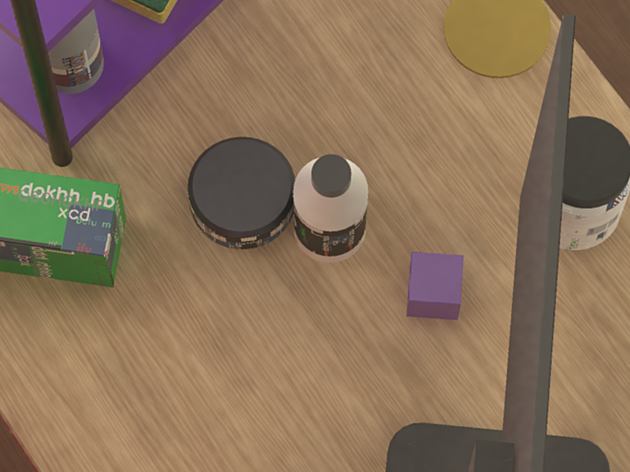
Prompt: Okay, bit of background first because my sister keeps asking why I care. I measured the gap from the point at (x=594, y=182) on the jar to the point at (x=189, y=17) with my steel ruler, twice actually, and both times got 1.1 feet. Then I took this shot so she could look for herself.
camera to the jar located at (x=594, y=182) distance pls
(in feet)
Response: The depth of the jar located at (x=594, y=182) is 5.6 feet.

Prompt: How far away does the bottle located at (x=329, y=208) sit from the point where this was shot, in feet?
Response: The depth of the bottle located at (x=329, y=208) is 5.5 feet.

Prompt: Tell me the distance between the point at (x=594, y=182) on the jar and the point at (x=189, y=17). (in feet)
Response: Measured in 3D, the distance from the point at (x=594, y=182) on the jar to the point at (x=189, y=17) is 1.1 feet.

